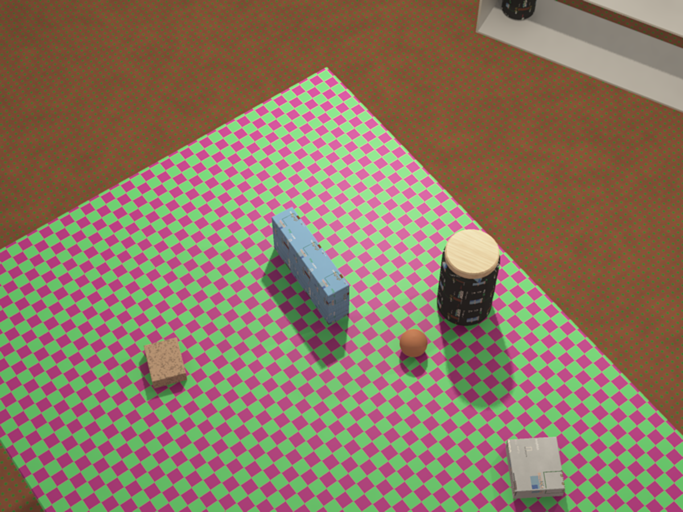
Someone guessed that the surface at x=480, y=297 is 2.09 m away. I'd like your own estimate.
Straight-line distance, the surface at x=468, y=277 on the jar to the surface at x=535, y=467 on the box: 0.29 m.
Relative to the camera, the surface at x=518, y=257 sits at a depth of 2.81 m.
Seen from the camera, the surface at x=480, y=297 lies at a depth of 1.85 m.
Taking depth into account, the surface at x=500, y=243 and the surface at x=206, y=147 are 0.95 m apart.
